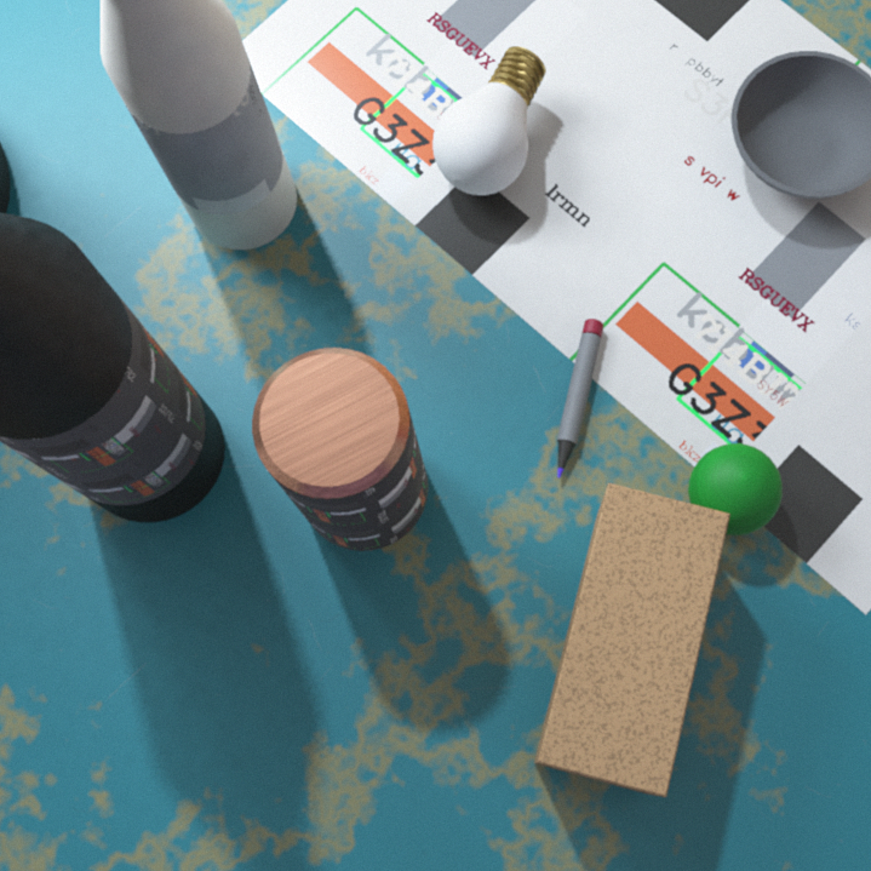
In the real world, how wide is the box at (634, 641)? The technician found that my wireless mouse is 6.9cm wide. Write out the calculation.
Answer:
Distance ≈ 49.9 cm
Edge pixels: (569, 623), (697, 656)
Apparent size = √((697 - 569)² + (656 - 623)²) = 132 px
Focal length ≈ 1120 px
Physical size = distance · apparent size / focal length = 49.9 · 132 / 1120 = 5.9 cm
